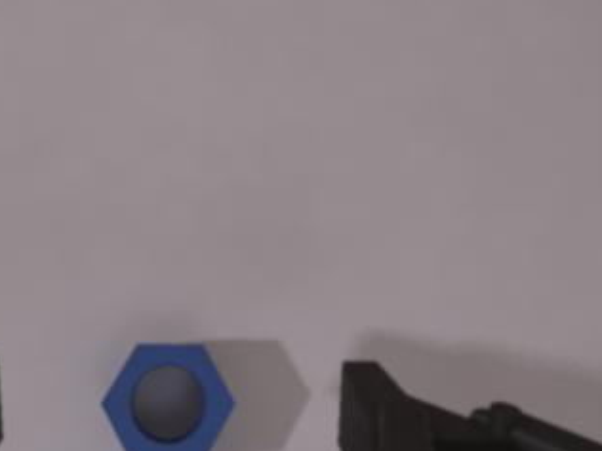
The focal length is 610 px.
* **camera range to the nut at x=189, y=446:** 6.4 inches
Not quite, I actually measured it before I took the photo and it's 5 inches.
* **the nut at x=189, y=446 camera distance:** 5 inches
